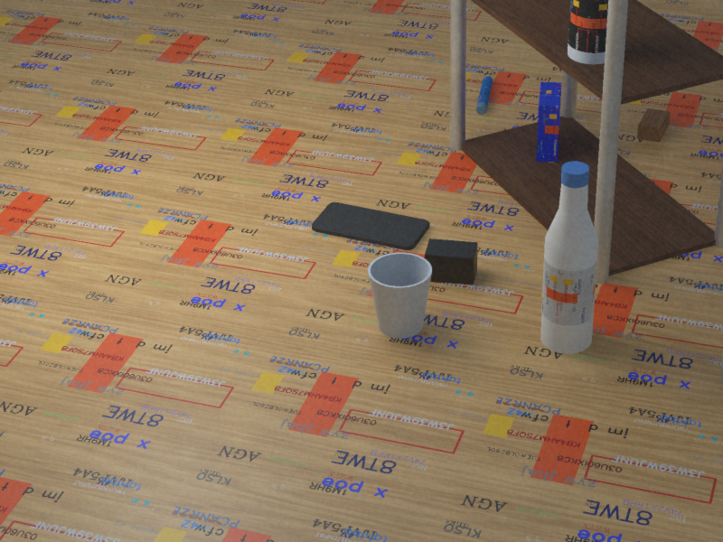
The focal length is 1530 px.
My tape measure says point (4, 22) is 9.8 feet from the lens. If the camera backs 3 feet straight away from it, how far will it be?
12.8 feet
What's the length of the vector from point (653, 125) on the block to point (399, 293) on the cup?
2.3 feet
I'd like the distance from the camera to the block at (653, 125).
8.2 feet
